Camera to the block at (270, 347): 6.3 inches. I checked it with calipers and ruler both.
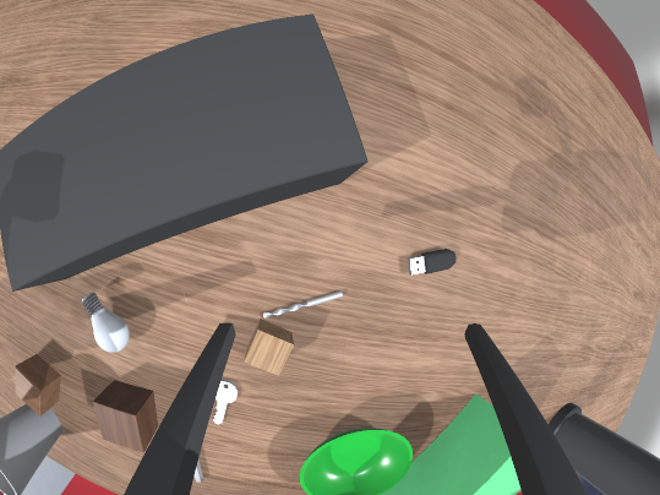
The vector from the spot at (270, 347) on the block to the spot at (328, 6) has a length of 10.6 inches.
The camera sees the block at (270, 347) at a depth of 6.3 inches.
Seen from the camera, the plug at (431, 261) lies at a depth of 7.6 inches.
